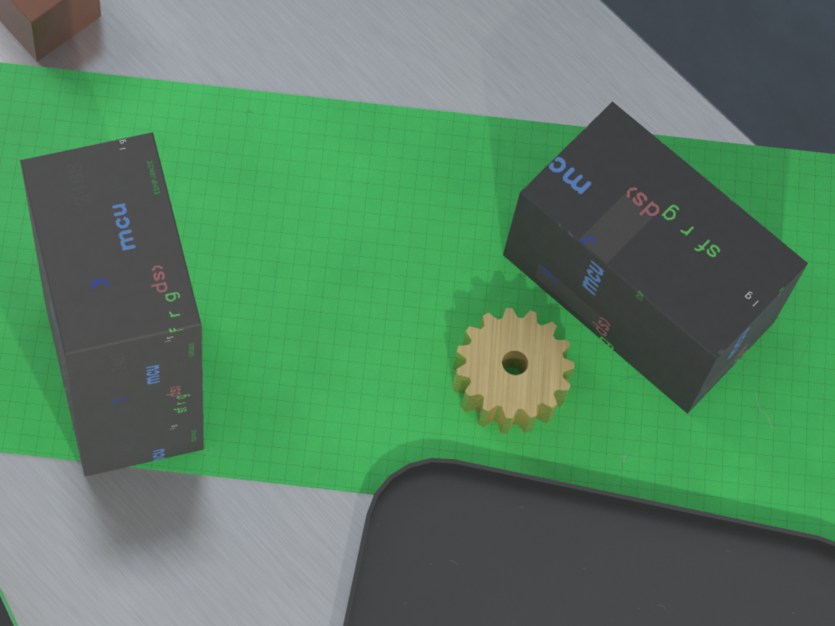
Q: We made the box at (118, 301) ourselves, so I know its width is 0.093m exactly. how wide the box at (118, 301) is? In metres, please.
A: 0.093m
